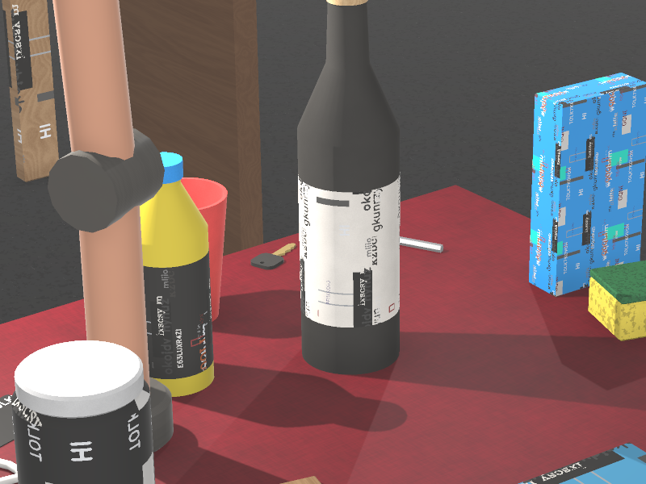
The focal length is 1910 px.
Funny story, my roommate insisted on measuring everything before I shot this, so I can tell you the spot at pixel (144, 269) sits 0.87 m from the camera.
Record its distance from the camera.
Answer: 0.87 m
